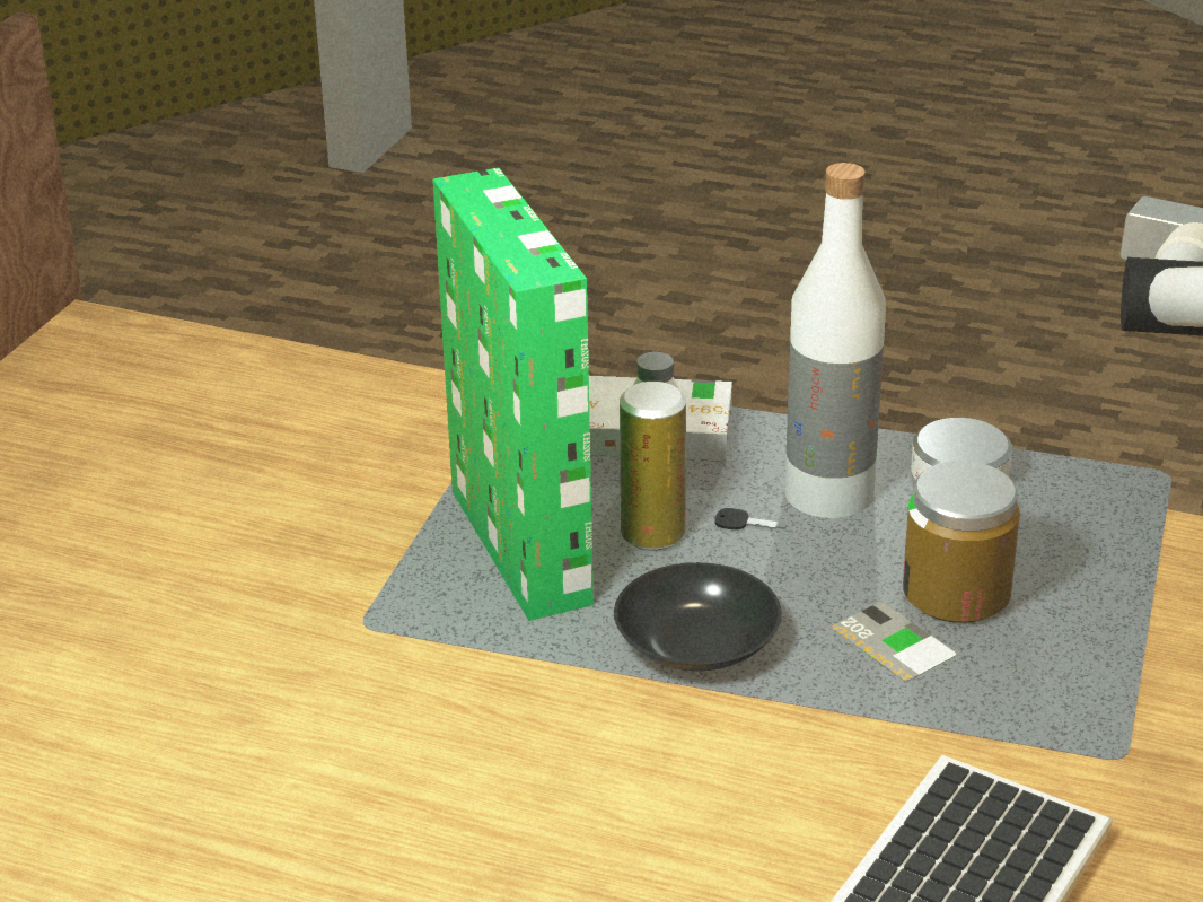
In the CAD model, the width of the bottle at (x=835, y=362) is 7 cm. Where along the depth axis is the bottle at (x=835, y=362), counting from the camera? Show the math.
Physical span ≈ 7.0 cm (given)
Edges: (790, 338), (882, 342)
Span in pixels = √((882 - 790)² + (342 - 338)²) = 92 px
Focal length ≈ 2210 px
Distance from the camera = focal length × physical span / span in pixels = 2210 × 7.0 / 92 = 168.2 cm
